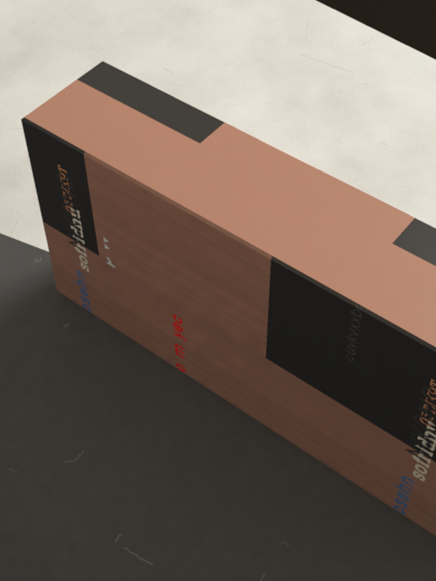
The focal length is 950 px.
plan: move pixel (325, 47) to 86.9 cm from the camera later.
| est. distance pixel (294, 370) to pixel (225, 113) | 18.1 cm |
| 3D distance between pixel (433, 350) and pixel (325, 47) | 26.5 cm |
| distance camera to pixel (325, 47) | 47.2 cm |
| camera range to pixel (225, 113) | 44 cm |
